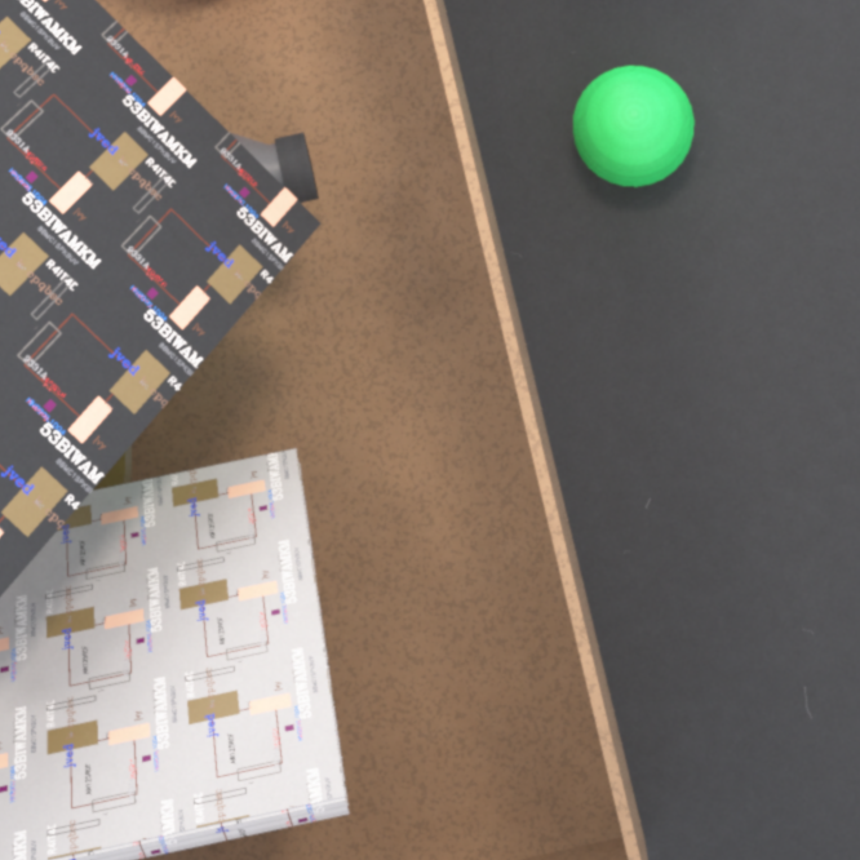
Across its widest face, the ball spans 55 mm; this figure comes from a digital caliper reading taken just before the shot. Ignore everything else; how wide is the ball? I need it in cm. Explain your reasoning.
Physical span = 5.5 cm (from the question)
So the width is 5.5 cm.
